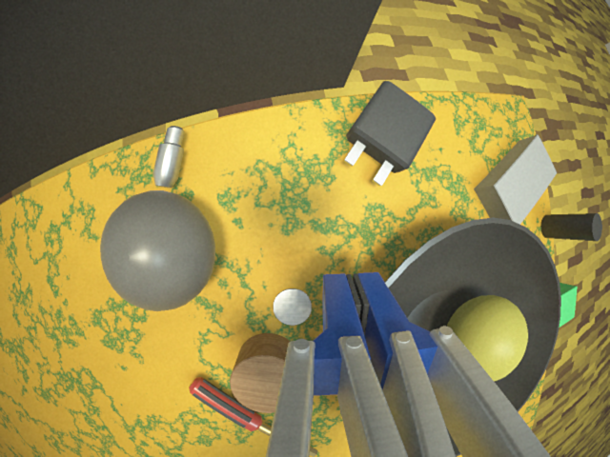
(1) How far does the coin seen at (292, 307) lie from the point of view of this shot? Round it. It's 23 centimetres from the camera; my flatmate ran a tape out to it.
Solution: 23 centimetres
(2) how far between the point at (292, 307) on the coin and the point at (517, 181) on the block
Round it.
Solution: About 25 centimetres
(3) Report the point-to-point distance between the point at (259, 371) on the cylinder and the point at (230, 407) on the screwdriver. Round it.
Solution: About 7 centimetres
